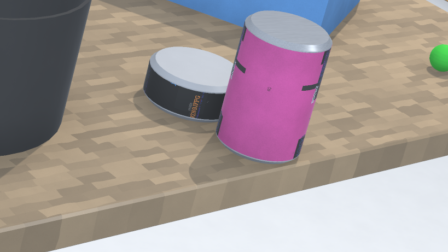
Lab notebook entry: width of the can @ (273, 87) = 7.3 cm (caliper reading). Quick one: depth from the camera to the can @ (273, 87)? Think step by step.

Real size ≈ 7.3 cm, as given
Edges: (230, 75), (315, 99)
Size in pixels = √((315 - 230)² + (99 - 75)²) = 88 px
Focal length ≈ 1410 px
Distance from the camera = focal length × real size / size in pixels = 1410 × 7.3 / 88 = 117.0 cm
